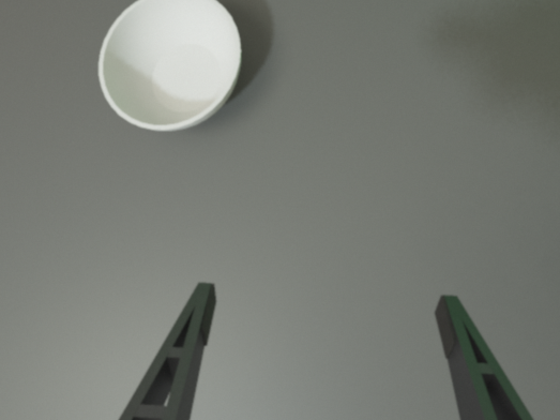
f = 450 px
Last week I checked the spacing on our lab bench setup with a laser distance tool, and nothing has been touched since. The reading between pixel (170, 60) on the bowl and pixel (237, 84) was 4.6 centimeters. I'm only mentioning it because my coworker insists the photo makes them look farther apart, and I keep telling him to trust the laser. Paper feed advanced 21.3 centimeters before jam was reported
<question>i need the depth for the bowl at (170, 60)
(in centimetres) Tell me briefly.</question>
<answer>28.2 centimeters from the camera.</answer>
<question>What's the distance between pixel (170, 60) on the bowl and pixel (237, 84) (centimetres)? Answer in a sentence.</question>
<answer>It comes to 4.6 centimeters.</answer>
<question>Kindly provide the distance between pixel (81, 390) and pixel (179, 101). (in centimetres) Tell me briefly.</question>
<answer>18 centimeters</answer>
